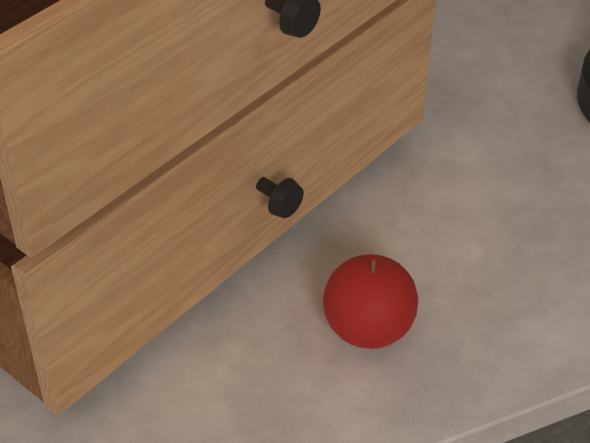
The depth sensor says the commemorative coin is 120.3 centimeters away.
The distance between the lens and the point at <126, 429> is 75.9 centimeters.
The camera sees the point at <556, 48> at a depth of 104.7 centimeters.
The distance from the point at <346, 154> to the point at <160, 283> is 19 centimeters.
